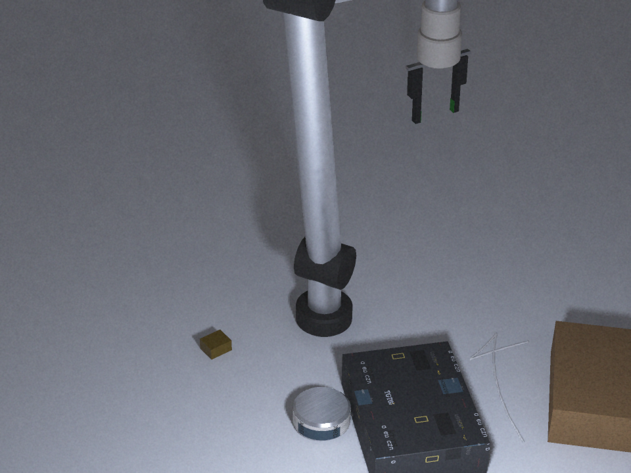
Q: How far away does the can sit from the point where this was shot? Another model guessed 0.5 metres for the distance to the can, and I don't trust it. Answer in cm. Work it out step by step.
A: Physical size ~ 8.3 cm
Opposite edges: (293, 413), (350, 413)
Size in the image = 350 - 293 = 57 px
Focal length ~ 1360 px
Distance = focal length * physical size / size in the image = 1360 * 8.3 / 57 = 198.0 cm
